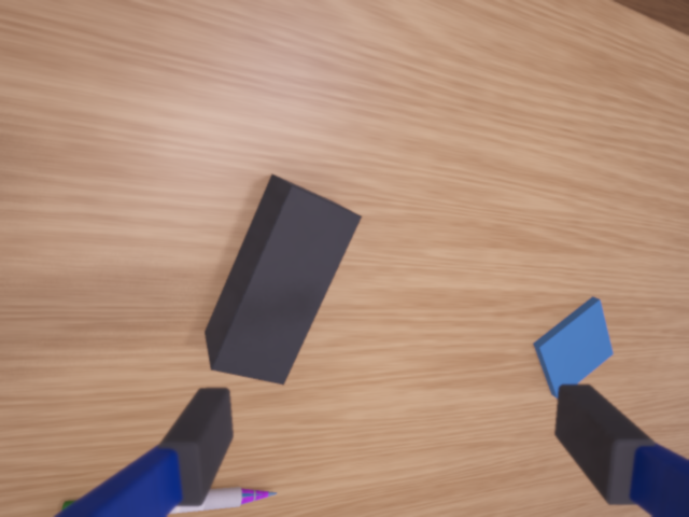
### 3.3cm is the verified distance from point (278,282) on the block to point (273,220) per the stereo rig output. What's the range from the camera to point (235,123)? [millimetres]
234

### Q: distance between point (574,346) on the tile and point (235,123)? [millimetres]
352

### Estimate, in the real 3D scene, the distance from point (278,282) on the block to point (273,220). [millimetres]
33

